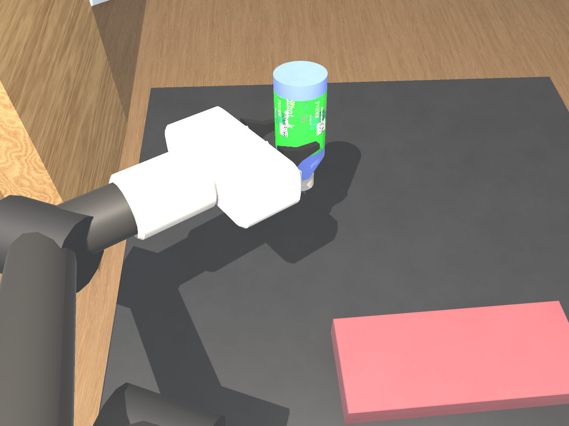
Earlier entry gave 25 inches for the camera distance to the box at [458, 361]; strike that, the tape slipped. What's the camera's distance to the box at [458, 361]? Around 21.8 inches.
